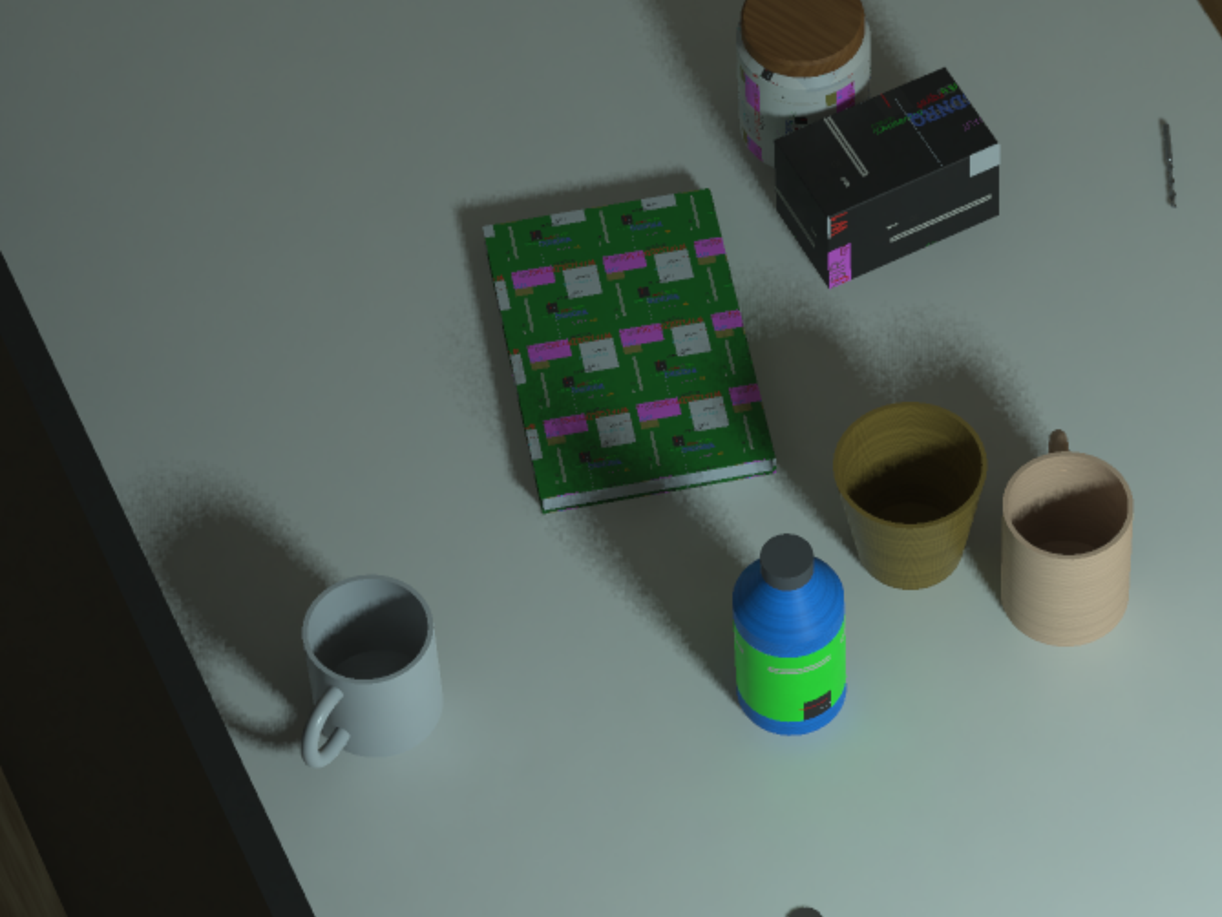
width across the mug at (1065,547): 0.07 metres
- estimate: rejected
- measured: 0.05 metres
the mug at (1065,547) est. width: 0.05 metres
